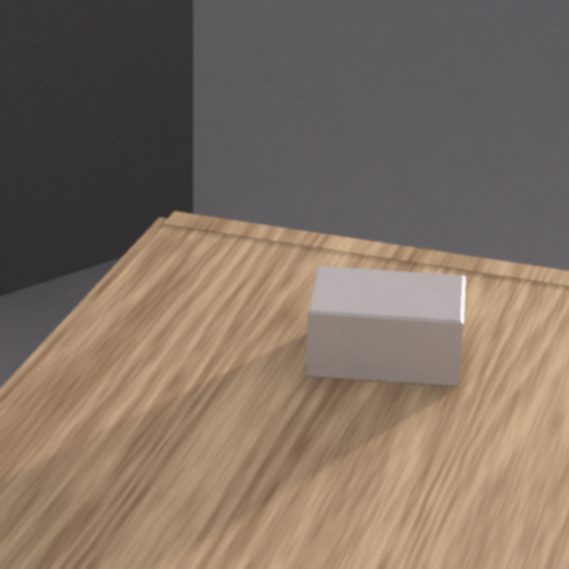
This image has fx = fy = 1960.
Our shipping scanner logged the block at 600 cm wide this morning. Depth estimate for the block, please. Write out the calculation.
600 cm can't be right, so I'll go by the picture.
Actual span ≈ 4.5 cm
Edges: (308, 321), (461, 331)
Span in the image = √((461 - 308)² + (331 - 321)²) = 153 px
Distance from the camera = focal length × actual span / span in the image = 1960 × 4.5 / 153 = 57.6 cm
